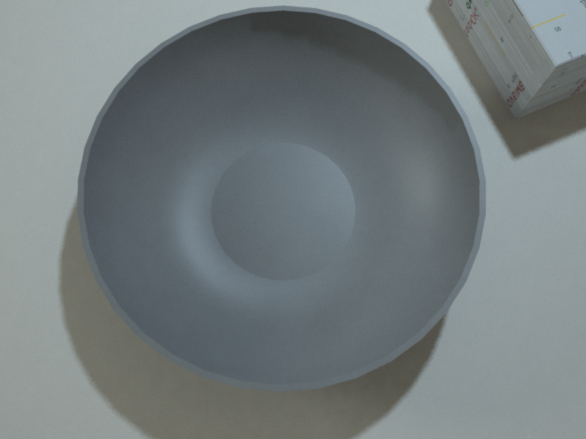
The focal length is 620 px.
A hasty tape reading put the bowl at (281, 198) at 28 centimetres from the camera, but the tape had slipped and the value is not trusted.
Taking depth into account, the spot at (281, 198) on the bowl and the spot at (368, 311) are 8 centimetres apart.
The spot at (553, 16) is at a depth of 31.4 centimetres.
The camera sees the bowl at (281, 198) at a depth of 34.5 centimetres.
